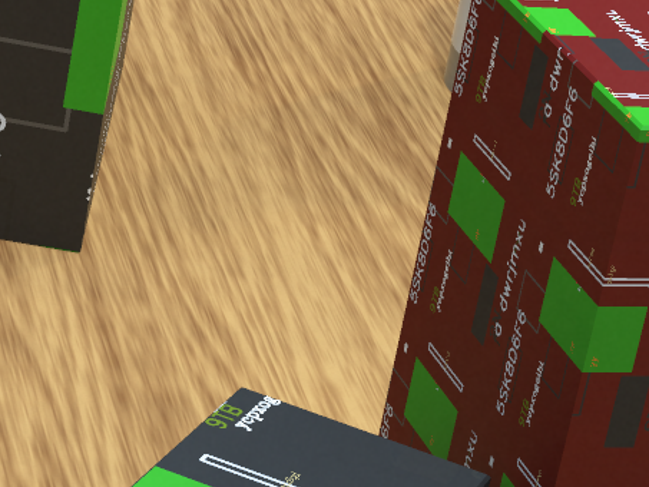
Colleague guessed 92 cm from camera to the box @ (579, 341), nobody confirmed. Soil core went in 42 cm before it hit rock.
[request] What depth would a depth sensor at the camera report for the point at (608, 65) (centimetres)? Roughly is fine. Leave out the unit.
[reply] 67
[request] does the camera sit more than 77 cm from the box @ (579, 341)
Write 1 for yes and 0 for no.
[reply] 0
